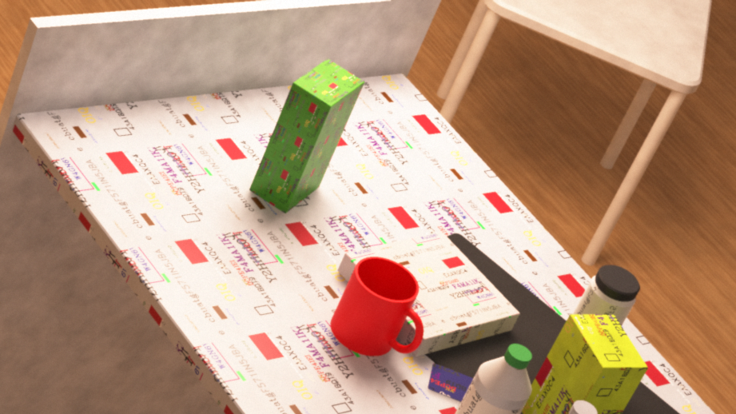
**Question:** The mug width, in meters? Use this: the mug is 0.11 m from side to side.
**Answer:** 0.11 m

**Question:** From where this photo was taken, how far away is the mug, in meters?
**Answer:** About 2.76 m

